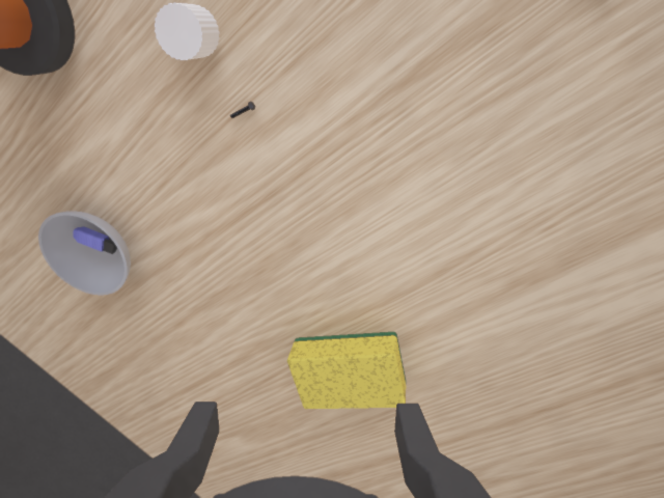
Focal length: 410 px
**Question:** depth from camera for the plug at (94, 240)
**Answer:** The camera is 421 millimeters from the plug at (94, 240).

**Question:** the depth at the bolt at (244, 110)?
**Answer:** Depth: 342 millimeters.

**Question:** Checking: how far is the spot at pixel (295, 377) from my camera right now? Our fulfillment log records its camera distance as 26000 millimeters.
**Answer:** It looks closer to 436 millimeters, so I'd double-check that 26000 millimeters.

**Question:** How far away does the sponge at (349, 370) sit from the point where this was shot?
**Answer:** About 418 millimeters.

